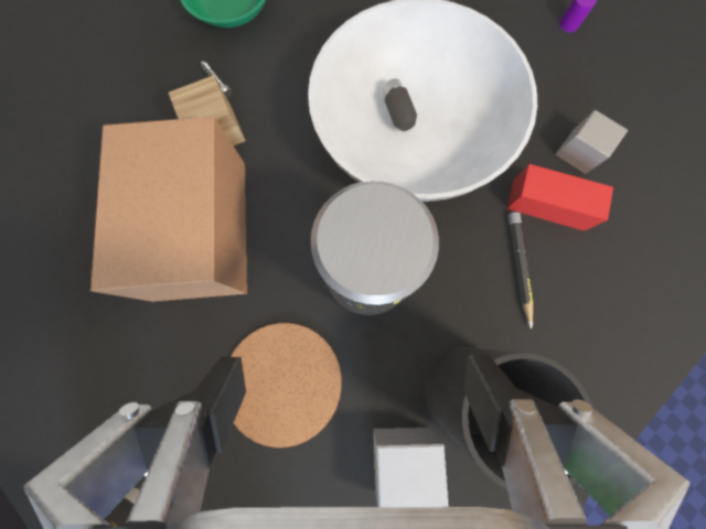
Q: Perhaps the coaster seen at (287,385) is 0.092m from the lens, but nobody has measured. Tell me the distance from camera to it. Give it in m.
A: 0.28m
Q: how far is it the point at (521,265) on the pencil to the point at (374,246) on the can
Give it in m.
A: 0.165m
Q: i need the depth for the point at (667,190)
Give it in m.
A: 0.316m
